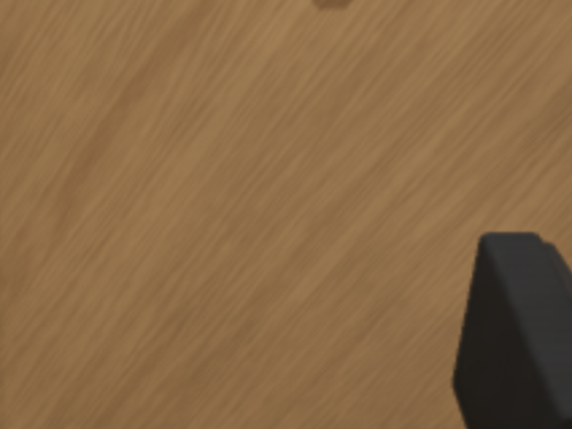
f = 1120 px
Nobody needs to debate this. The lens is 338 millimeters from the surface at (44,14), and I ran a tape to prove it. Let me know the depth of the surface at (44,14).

338 millimeters, as you mentioned.

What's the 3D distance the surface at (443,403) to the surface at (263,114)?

It comes to 152 millimeters.

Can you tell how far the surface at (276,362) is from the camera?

The depth is 433 millimeters.

